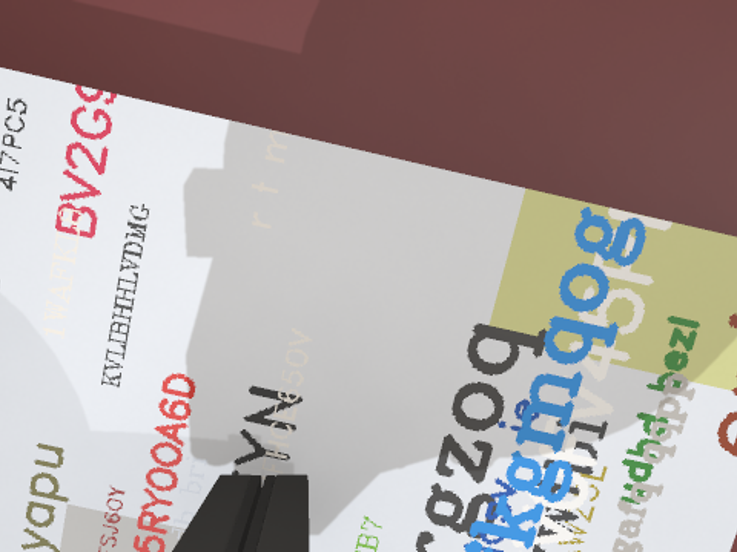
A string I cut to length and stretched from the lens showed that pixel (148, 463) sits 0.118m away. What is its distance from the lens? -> 0.118m
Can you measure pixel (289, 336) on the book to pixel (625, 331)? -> roughly 0.056m
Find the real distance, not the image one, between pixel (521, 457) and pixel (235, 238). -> roughly 0.062m
